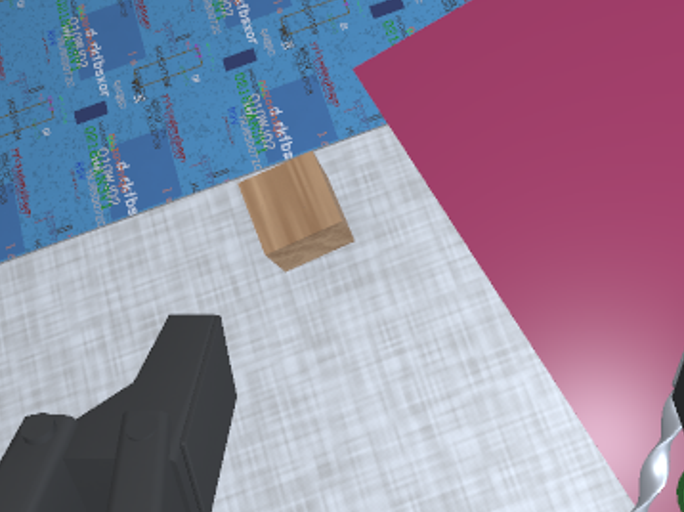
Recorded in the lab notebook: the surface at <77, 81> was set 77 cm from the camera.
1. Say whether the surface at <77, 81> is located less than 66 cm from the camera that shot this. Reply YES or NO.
NO
